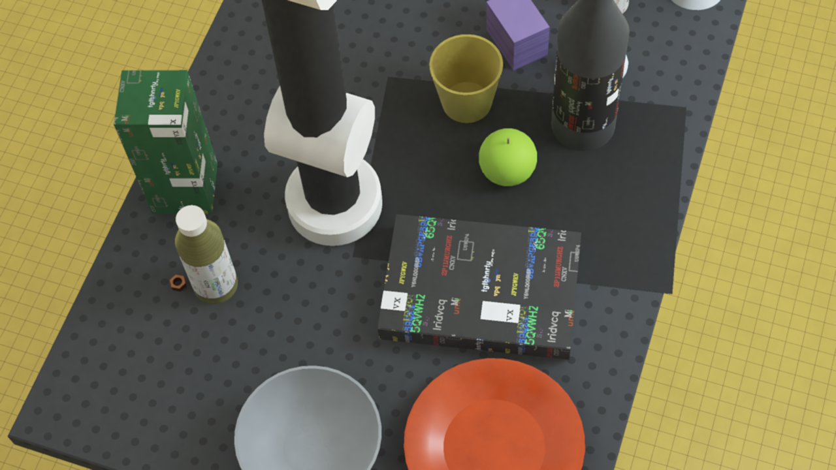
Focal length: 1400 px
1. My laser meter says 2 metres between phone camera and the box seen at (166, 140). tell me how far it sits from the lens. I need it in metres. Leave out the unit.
2
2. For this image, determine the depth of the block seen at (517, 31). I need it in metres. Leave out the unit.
2.24
